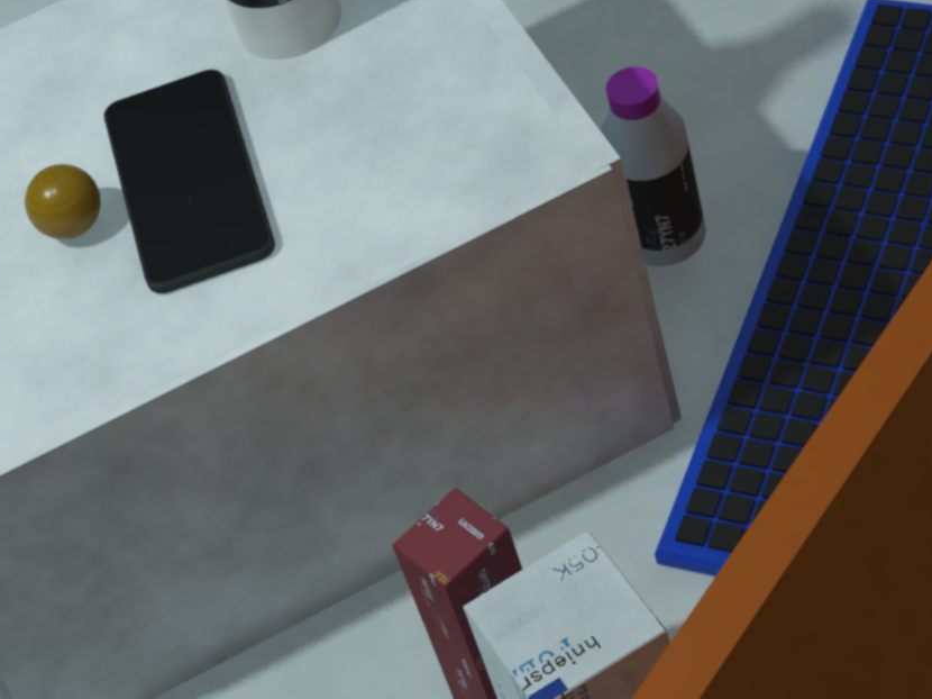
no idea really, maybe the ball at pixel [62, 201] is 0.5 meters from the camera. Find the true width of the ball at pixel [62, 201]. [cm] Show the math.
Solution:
Distance: about 136.4 cm
Edge pixels: (25, 201), (100, 201)
Apparent size = 100 - 25 = 75 px
Focal length: about 2630 px
Real size = distance * apparent size / focal length = 136.4 * 75 / 2630 = 3.9 cm
